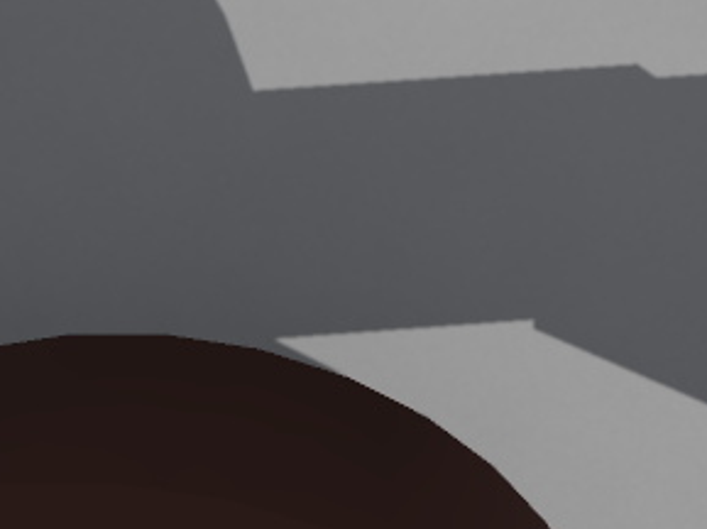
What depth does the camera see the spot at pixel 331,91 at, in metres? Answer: 0.096
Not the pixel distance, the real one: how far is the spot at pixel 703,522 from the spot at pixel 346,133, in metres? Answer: 0.052
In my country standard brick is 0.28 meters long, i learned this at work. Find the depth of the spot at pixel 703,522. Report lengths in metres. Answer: 0.111
